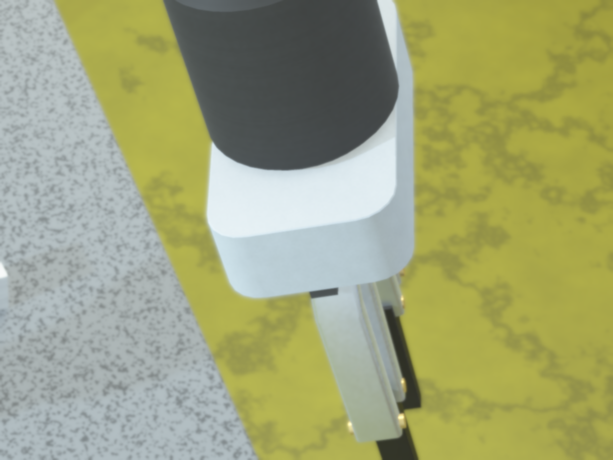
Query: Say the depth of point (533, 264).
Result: about 2.43 meters
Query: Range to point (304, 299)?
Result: about 2.39 meters
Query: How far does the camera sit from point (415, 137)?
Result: about 2.55 meters
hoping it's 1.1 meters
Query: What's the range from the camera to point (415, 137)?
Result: about 2.55 meters
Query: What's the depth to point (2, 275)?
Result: about 1.31 meters
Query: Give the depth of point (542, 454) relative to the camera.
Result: about 2.27 meters
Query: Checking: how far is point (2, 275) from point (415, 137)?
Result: about 1.27 meters
